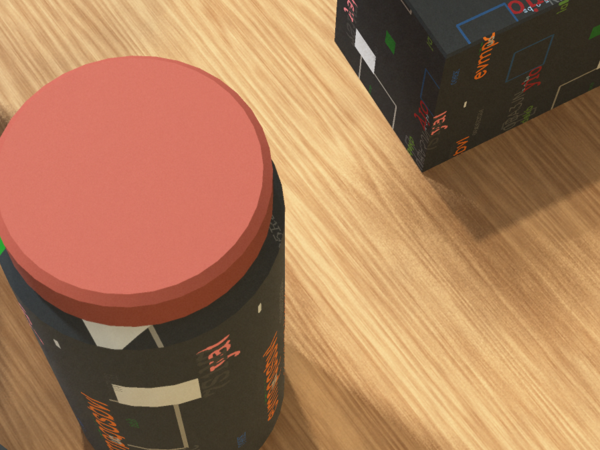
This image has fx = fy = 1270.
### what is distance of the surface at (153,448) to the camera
13 inches

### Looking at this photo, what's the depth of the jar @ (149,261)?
10 inches

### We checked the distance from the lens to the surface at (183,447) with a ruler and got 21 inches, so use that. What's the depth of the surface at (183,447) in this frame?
21 inches

